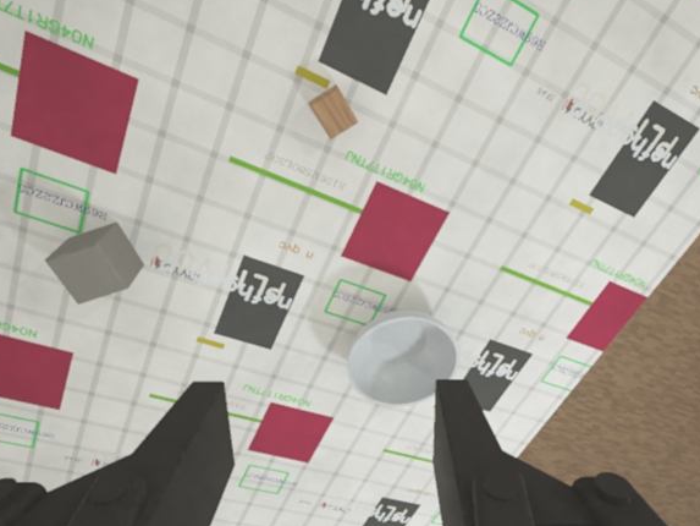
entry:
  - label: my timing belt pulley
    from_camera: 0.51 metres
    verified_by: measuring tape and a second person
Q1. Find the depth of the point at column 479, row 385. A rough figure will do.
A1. 0.44 metres

